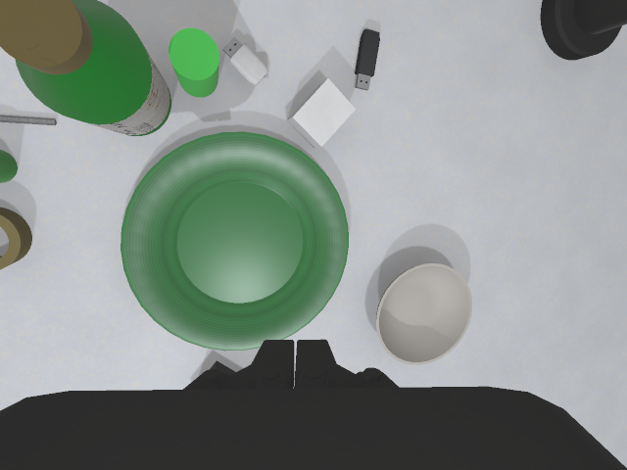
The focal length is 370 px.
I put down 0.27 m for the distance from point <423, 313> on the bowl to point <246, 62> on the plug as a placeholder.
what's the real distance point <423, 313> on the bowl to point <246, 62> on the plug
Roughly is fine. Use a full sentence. Point <423, 313> on the bowl and point <246, 62> on the plug are 0.3 m apart.
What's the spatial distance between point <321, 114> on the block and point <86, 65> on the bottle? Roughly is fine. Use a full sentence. From point <321, 114> on the block to point <86, 65> on the bottle it is 0.19 m.
